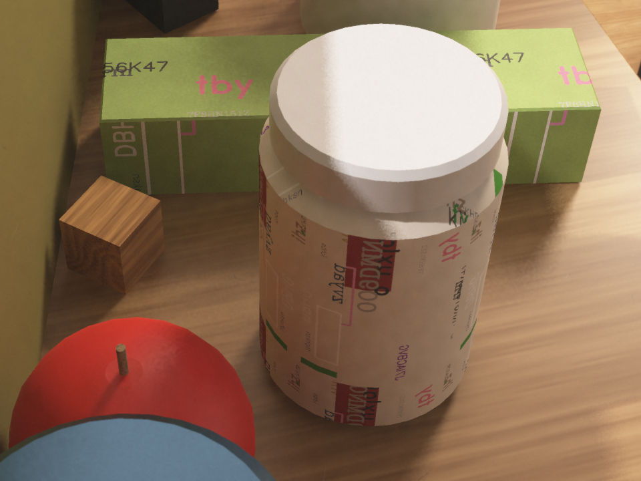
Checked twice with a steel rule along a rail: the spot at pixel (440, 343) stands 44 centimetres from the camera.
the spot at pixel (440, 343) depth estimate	44 centimetres
